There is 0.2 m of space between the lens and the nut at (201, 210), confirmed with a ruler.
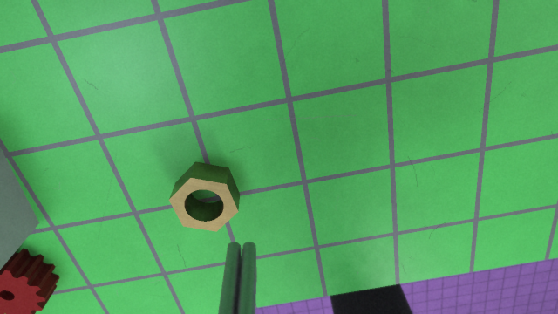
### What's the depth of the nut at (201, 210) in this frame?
0.2 m

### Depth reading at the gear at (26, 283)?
0.207 m

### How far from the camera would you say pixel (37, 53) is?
0.164 m

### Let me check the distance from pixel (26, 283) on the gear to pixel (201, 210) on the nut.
0.11 m

